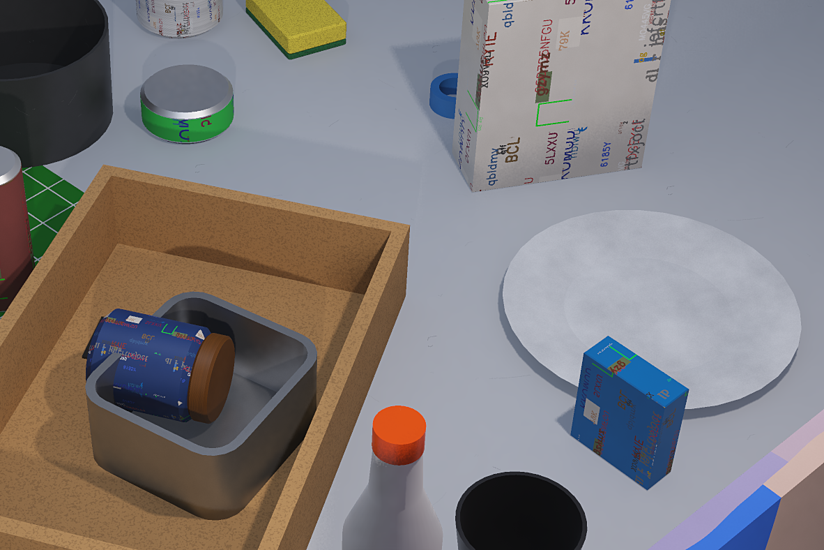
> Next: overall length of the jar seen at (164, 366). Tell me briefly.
close to 108 mm
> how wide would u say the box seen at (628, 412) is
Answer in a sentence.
It's about 82 mm across.
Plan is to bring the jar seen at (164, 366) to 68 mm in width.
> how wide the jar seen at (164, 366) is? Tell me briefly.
Around 70 mm across.
